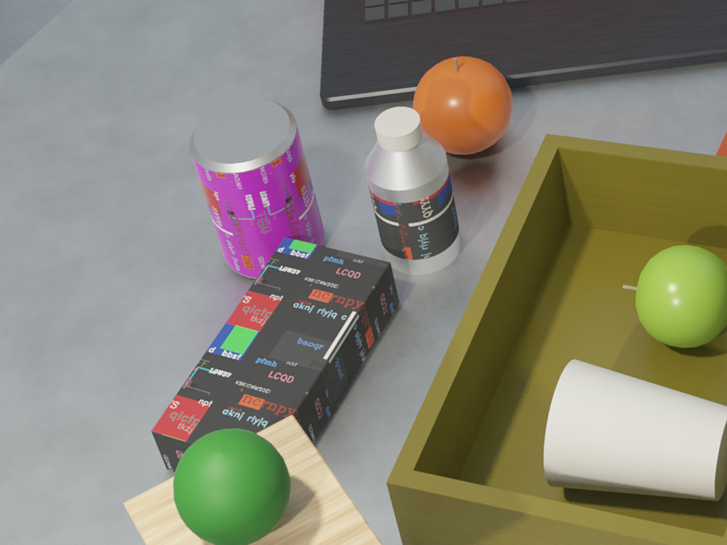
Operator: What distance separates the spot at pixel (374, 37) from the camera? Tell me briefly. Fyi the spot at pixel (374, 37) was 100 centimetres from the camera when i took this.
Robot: According to the information above, 100 centimetres.
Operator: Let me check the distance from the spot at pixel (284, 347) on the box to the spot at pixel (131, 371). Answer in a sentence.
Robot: I get 9.4 centimetres.
